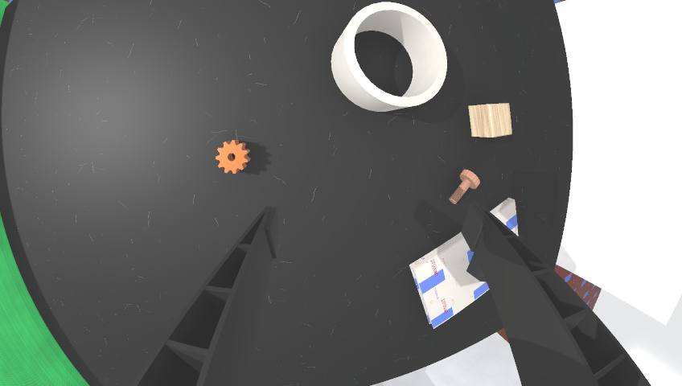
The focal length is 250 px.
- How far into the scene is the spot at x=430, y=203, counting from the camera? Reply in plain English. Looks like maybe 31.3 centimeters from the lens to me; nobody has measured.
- The spot at x=430, y=203 is at a depth of 26.4 centimeters.
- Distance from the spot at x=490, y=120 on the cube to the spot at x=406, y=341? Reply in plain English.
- The straight-line distance between the spot at x=490, y=120 on the cube and the spot at x=406, y=341 is 30.4 centimeters.
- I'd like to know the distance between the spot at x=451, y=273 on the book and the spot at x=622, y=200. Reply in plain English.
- Going straight from the spot at x=451, y=273 on the book to the spot at x=622, y=200 covers 52.2 centimeters.
